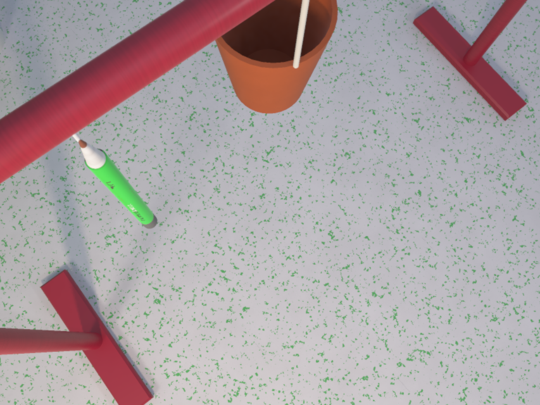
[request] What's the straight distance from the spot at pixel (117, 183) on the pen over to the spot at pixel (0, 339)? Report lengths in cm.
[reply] ~15.1 cm
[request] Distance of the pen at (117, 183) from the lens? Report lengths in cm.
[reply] ~24.1 cm
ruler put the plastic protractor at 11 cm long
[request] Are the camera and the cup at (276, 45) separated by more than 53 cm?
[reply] no
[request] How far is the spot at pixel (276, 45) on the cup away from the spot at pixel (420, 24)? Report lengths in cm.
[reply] ~34.1 cm
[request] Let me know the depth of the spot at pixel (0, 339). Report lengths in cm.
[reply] ~31.8 cm
